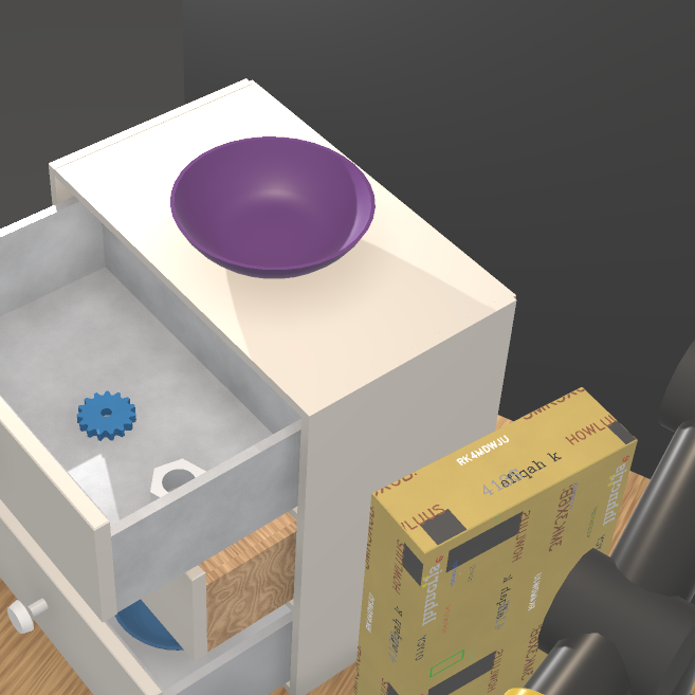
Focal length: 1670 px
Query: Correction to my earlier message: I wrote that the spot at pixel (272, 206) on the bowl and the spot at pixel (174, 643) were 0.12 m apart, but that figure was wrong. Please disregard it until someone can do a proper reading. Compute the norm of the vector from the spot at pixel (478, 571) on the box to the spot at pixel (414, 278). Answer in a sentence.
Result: My estimate is 0.219 m.
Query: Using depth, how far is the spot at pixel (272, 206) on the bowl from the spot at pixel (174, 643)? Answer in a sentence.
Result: I'd say 0.38 m.
